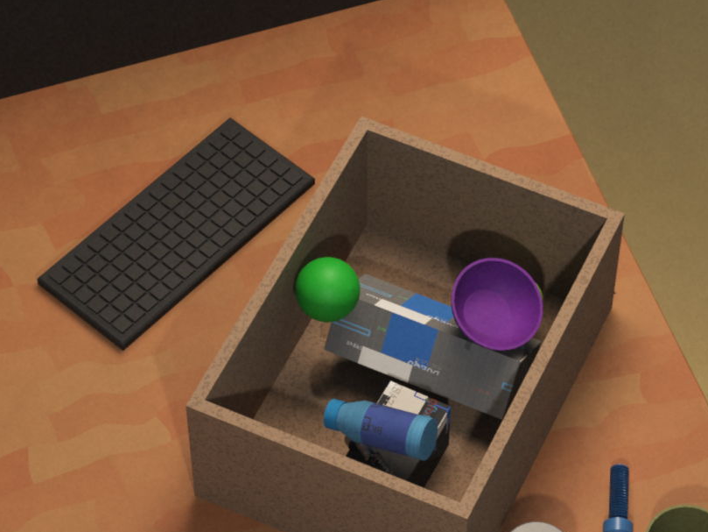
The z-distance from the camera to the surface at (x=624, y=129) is 3.83 m.
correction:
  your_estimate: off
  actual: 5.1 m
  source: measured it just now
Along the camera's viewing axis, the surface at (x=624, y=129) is 5.1 m out.
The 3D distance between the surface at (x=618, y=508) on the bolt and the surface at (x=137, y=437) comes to 0.67 m.
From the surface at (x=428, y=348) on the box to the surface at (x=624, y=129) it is 1.58 m.
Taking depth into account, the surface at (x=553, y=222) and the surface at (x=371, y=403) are 0.4 m apart.
